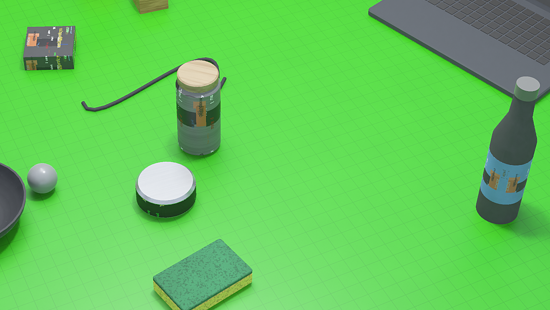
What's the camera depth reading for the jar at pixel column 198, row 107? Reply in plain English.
The jar at pixel column 198, row 107 sits 1.52 metres from the camera.
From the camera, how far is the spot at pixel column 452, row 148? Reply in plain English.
Relative to the camera, the spot at pixel column 452, row 148 sits at a depth of 1.62 metres.
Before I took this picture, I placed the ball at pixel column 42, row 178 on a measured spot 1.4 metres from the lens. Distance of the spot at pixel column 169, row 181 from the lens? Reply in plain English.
Measured from the camera, the spot at pixel column 169, row 181 is 1.41 metres away.
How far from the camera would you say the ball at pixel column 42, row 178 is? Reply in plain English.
In camera coordinates, the ball at pixel column 42, row 178 has a depth of 1.4 metres.
